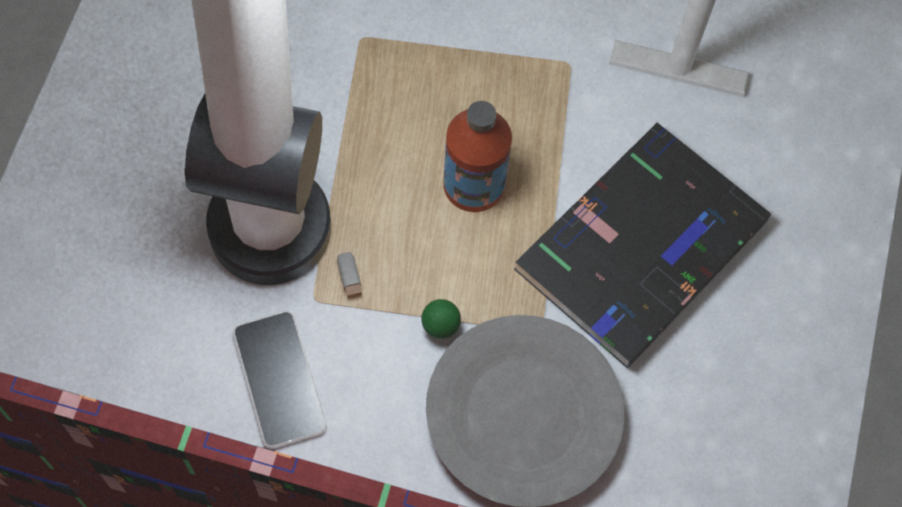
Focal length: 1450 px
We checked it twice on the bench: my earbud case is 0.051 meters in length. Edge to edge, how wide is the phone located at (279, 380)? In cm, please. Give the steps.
Distance from the camera ≈ 154.6 cm
Opposite edges: (248, 388), (310, 370)
Apparent size = √((310 - 248)² + (388 - 370)²) = 65 px
Real size = distance from the camera · apparent size / focal length = 154.6 · 65 / 1450 = 6.9 cm
